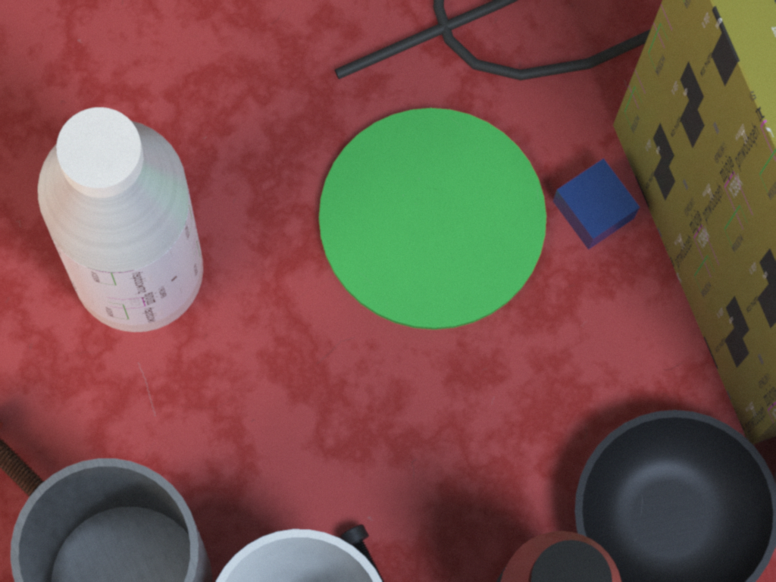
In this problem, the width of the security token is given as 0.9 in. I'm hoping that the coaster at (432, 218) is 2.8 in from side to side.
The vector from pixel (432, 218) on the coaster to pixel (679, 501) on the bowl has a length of 6.3 in.
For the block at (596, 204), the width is 1.1 in.
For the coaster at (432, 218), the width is 3.8 in.
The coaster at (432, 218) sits 40.4 in from the camera.
